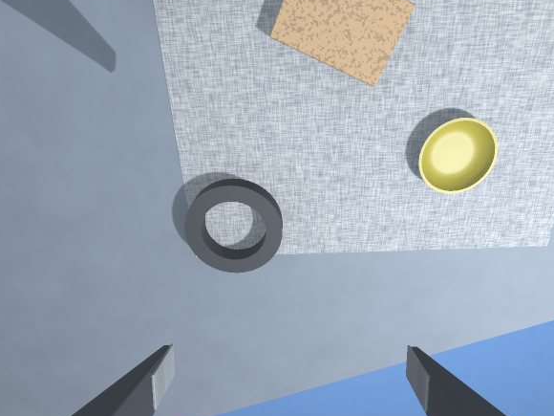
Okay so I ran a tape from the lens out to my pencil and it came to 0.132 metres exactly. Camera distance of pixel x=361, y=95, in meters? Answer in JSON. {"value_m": 0.37}
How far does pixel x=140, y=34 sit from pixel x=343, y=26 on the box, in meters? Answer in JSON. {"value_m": 0.198}
